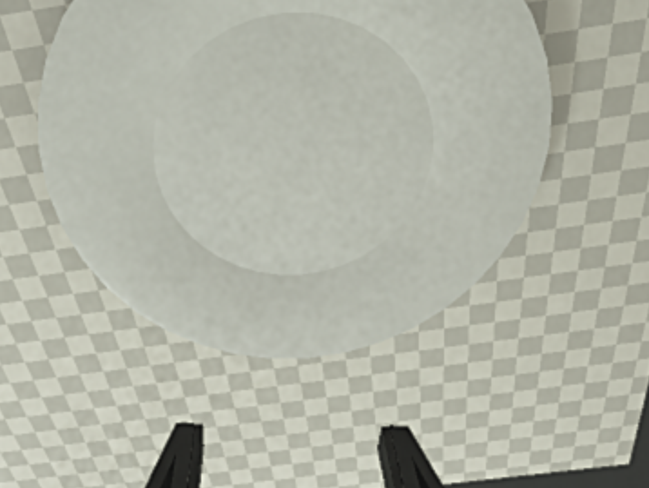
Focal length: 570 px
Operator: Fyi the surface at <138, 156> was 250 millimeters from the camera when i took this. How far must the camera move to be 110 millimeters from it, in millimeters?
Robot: 140 millimeters
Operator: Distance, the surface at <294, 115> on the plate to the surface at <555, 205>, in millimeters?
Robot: 140 millimeters
